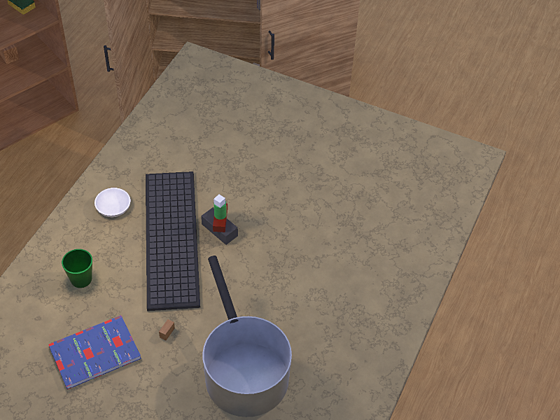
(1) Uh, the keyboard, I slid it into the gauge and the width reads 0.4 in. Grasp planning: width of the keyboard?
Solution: I think there's been a mix-up: it looks like 0.4 feet, not 0.4 in.
